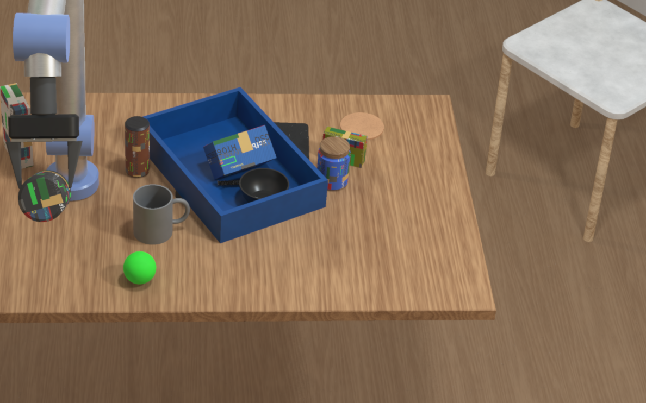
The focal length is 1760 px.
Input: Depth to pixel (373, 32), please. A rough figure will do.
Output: Its depth is about 5.7 metres.
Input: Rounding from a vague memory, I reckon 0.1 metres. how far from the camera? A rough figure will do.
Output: 5.7 metres.
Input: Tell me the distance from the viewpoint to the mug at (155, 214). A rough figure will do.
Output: Around 3.6 metres.
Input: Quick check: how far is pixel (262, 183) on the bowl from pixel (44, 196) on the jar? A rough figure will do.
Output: Close to 0.8 metres.
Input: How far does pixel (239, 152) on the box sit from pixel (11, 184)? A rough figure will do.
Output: Estimated: 0.5 metres.
